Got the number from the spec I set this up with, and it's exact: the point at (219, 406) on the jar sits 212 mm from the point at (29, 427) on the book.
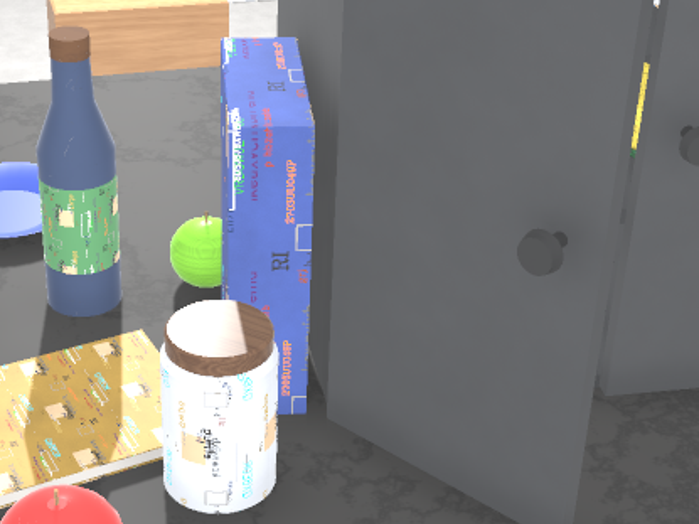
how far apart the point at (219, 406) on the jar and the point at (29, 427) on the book 212 mm.
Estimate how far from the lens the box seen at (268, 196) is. 1116 mm.
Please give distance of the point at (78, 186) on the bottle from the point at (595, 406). 502 mm.
